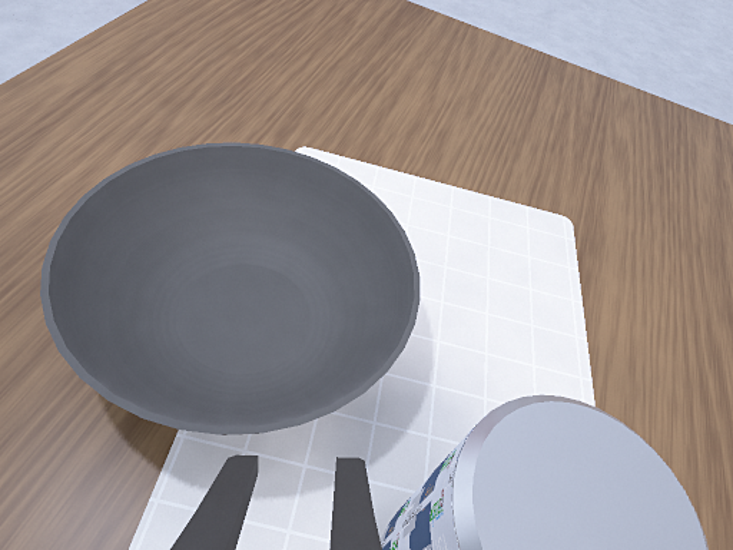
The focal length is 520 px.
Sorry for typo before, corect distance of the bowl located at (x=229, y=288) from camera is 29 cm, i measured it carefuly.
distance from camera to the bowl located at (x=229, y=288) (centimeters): 29
